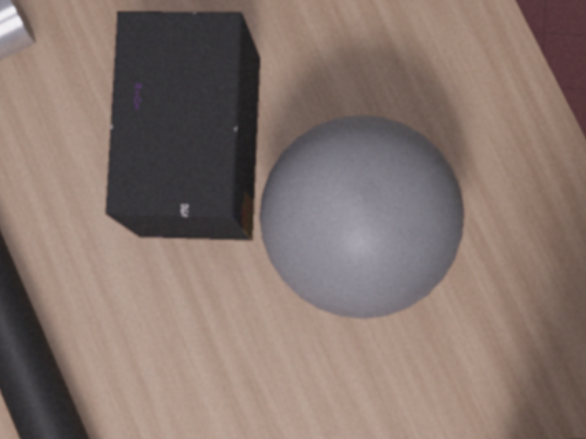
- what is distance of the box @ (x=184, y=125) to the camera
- ~496 mm
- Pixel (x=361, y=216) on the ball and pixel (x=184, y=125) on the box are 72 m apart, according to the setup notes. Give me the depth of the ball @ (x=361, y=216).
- ~479 mm
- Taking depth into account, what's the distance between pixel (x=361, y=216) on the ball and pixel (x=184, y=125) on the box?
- I think there's been a mix-up: it looks like 72 mm, not 72 m.
